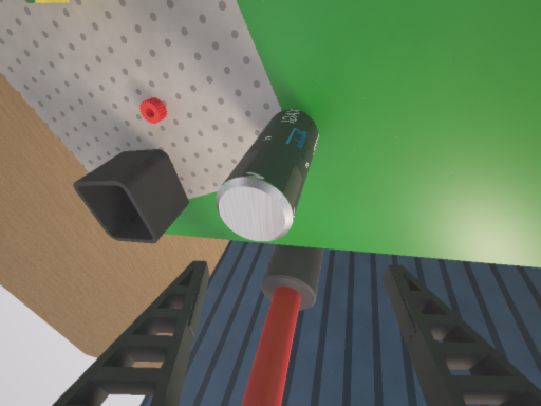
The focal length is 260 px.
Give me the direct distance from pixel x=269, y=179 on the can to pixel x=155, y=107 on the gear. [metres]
Roughly 0.193 m.

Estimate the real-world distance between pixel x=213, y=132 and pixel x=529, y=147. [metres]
Roughly 0.294 m.

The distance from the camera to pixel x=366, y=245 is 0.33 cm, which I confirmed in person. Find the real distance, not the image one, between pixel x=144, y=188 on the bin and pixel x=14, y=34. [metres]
Roughly 0.22 m.

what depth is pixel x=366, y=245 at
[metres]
It looks closer to 0.334 m, so I'd double-check that 0.33 cm.

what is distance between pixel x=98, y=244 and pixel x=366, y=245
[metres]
Roughly 2.458 m.

